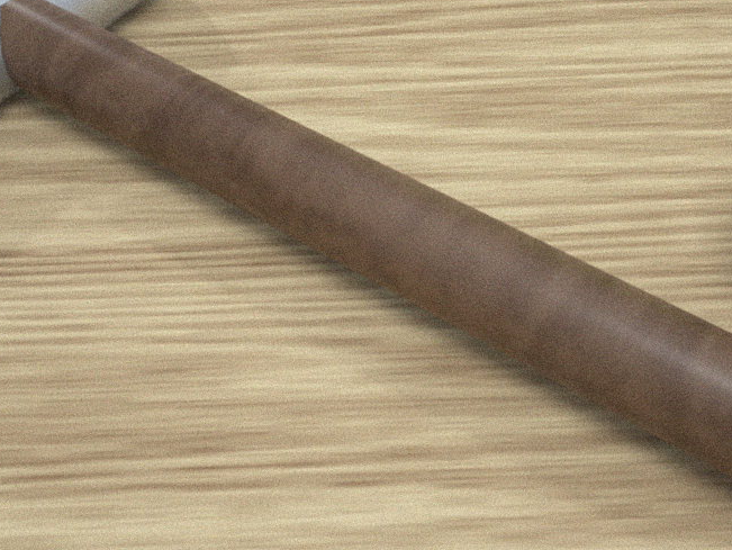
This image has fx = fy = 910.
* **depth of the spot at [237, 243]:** 0.222 m
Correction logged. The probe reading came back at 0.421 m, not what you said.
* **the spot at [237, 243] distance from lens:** 0.421 m
